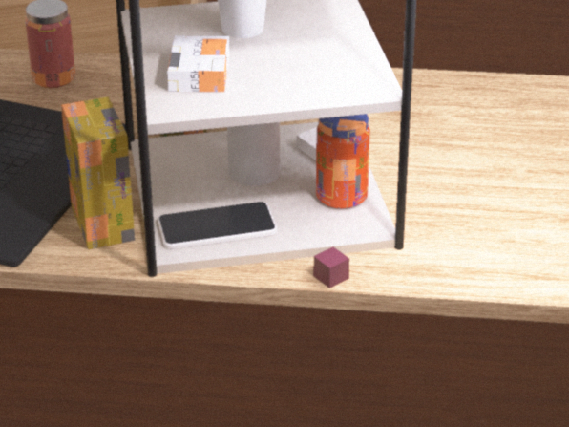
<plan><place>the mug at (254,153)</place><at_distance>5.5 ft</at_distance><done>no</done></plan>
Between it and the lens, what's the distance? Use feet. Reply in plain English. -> Maybe 6.4 ft.
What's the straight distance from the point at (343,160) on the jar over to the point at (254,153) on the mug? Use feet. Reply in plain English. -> 0.4 ft
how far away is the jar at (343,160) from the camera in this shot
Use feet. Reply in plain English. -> It's 6.2 ft away.
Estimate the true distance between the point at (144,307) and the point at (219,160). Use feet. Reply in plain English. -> It comes to 4 ft.
